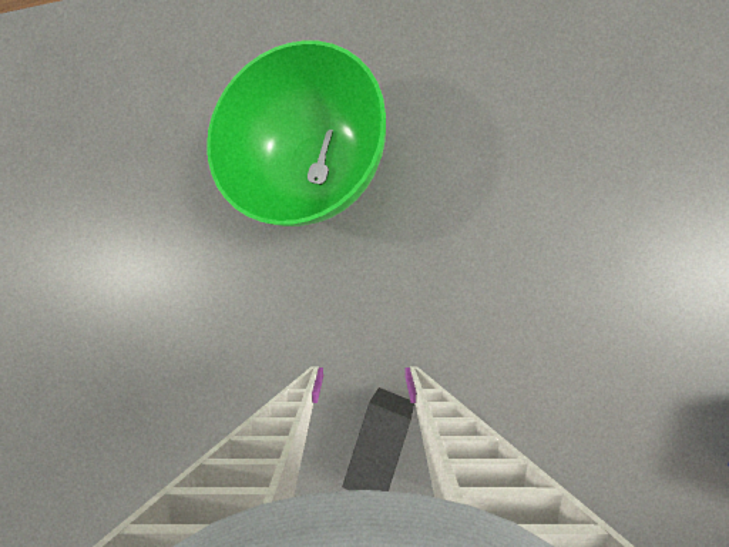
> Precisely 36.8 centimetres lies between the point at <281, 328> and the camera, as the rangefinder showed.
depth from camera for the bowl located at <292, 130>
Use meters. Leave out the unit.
0.379
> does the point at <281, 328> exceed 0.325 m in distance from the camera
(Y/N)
Y
